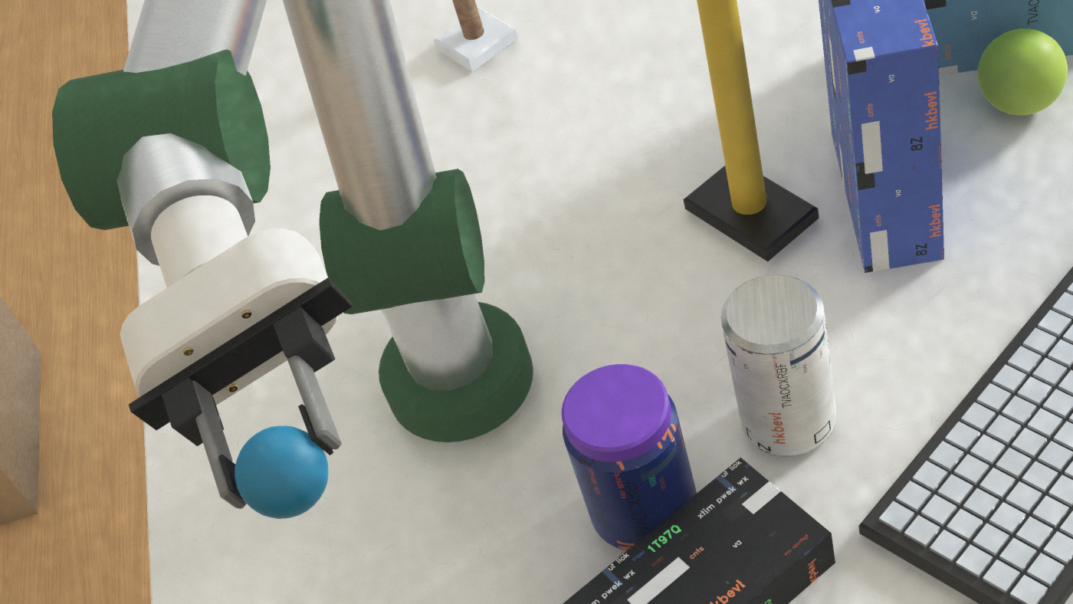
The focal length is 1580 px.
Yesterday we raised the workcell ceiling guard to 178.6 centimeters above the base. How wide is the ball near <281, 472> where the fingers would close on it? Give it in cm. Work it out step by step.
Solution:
Depth ≈ 71.8 cm
Edges: (246, 503), (313, 443)
Apparent size = √((313 - 246)² + (503 - 443)²) = 90 px
Real size = depth × apparent size / focal length = 71.8 × 90 / 1580 = 4.1 cm
